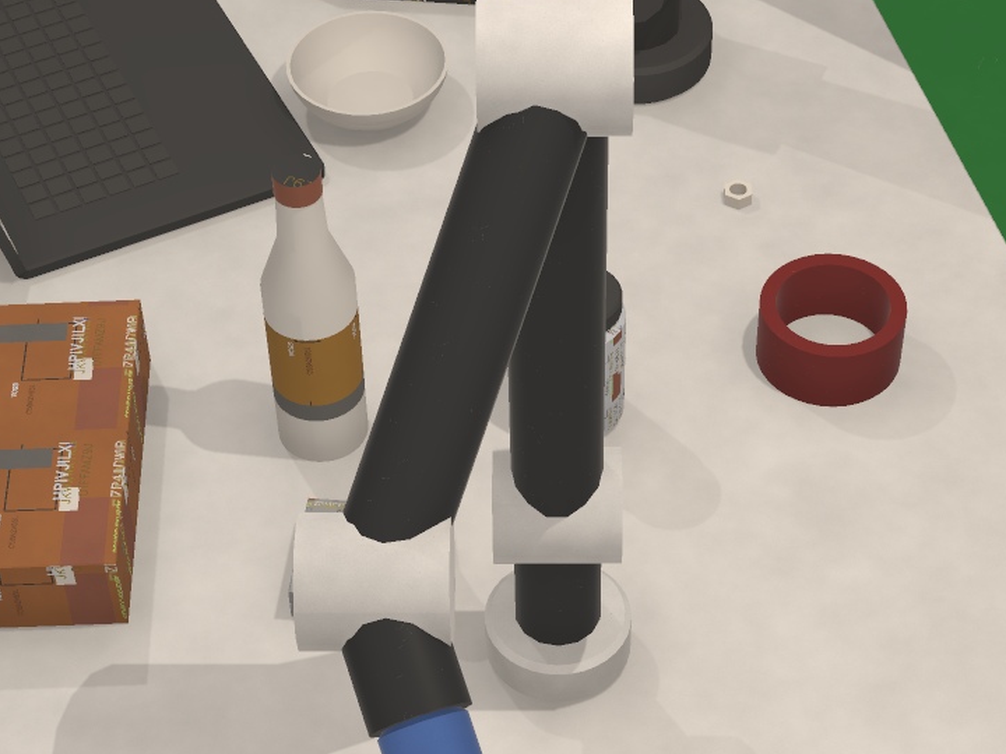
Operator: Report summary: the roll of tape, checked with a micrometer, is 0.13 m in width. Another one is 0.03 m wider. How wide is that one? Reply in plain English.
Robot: That comes to 0.16 m.
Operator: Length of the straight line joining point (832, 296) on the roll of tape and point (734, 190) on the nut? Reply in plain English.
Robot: 0.19 m
